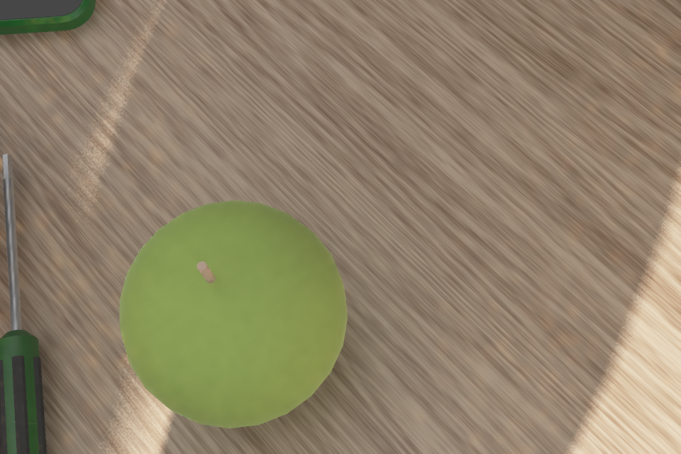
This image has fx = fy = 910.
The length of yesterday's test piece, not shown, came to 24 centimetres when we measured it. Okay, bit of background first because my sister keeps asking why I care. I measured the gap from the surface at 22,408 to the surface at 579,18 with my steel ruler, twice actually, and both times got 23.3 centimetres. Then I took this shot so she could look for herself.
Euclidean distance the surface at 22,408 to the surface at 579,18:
23.3 centimetres
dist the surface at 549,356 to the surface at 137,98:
17.4 centimetres
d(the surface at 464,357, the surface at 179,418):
9.3 centimetres
